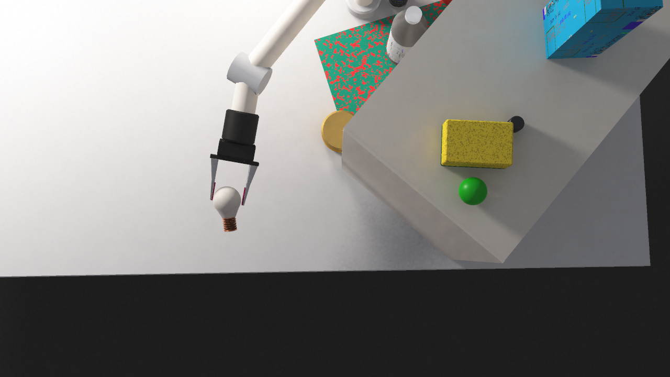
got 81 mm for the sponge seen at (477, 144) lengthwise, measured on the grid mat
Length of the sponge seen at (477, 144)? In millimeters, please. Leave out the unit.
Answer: 81
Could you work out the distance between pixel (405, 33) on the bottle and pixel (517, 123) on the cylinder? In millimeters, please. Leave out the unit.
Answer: 313
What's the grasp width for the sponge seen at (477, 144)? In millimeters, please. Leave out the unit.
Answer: 54
